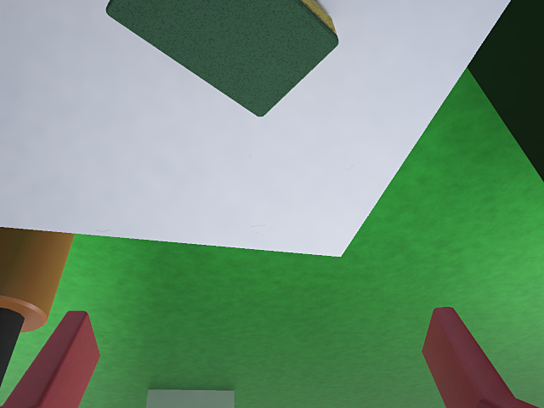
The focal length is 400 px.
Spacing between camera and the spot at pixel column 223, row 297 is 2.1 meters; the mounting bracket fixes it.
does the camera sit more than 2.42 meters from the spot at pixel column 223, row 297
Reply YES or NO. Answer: NO
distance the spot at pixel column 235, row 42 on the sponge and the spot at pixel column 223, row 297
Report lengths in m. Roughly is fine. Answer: ~1.99 meters
